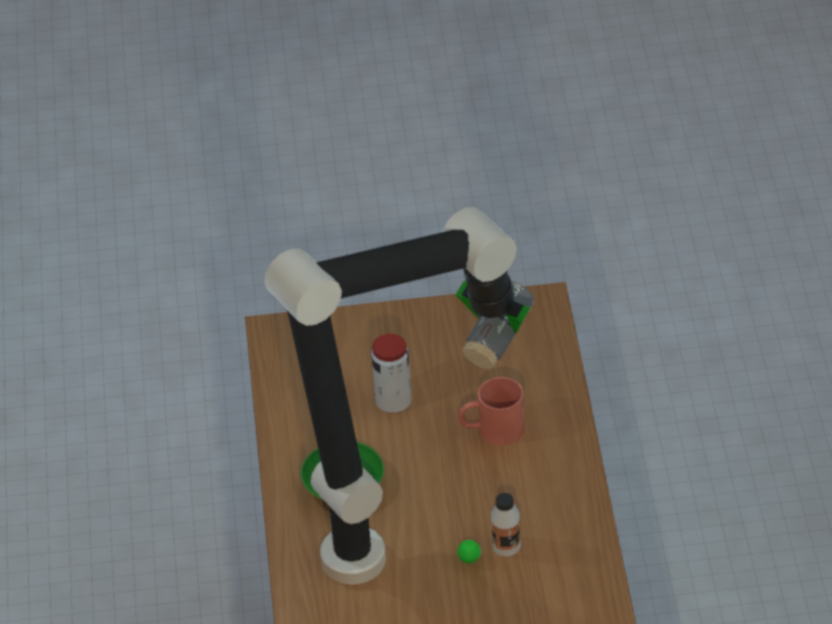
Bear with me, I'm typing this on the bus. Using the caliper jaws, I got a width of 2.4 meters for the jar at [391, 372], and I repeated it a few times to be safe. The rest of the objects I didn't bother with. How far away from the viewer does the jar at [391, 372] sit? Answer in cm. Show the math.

2.4 meters can't be right, so I'll go by the picture.
Actual size ~ 6.1 cm
Edge pixels: (373, 374), (409, 371)
Size in the image = sqrt((409 - 373)**2 + (374 - 371)**2) = 36 px
Focal length ~ 3100 px
Distance from the camera = focal length * actual size / size in the image = 3100 * 6.1 / 36 = 525.3 cm
